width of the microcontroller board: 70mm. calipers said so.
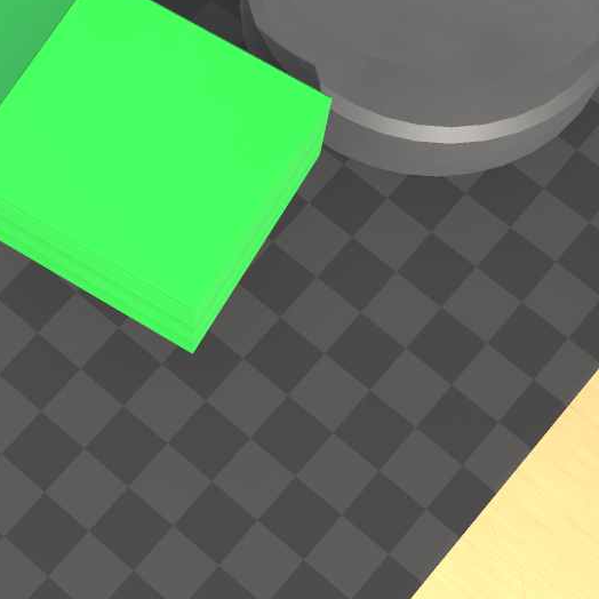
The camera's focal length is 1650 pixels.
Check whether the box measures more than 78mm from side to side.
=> yes
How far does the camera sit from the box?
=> 520mm
